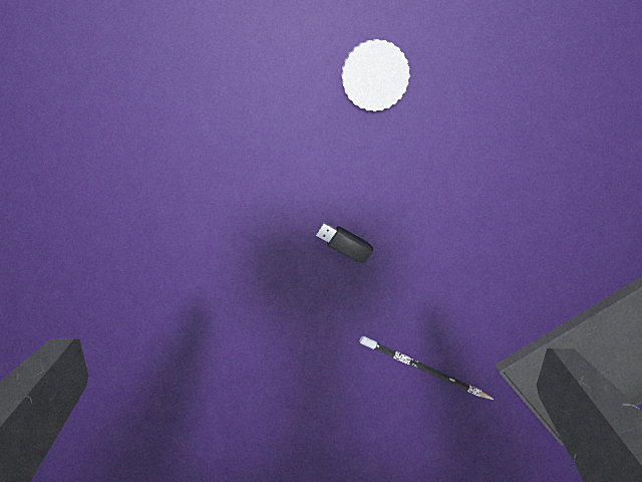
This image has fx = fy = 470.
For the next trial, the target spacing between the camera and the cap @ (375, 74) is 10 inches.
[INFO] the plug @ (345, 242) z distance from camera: 14.4 inches
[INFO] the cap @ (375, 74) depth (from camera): 12.3 inches
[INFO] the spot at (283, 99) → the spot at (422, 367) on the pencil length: 10.3 inches
